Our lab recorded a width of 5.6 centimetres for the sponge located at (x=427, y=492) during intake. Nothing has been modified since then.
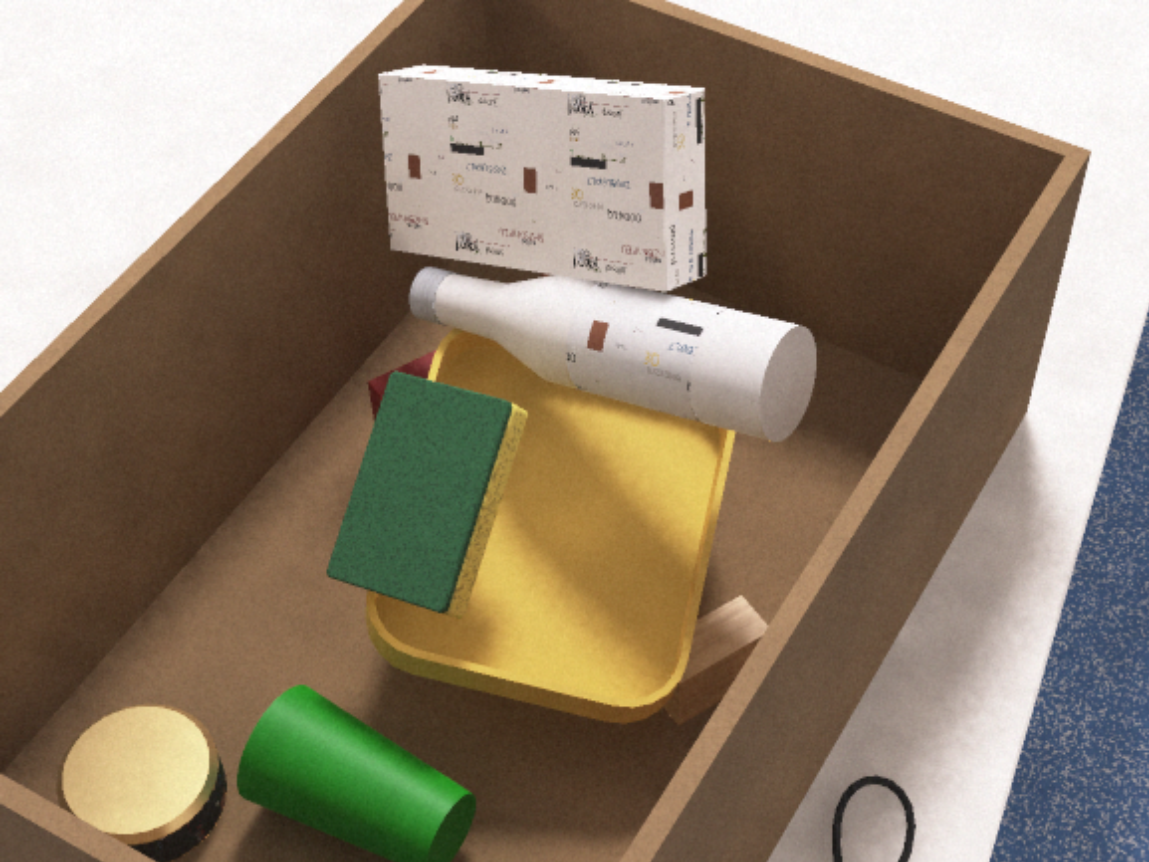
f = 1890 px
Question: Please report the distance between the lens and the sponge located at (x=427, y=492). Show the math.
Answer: Actual size: about 5.6 cm (from the question)
Edges: (358, 470), (495, 513)
Size in pixels = sqrt((495 - 358)^2 + (513 - 470)^2) = 144 px
Depth = focal length * actual size / size in pixels = 1890 * 5.6 / 144 = 73.5 cm
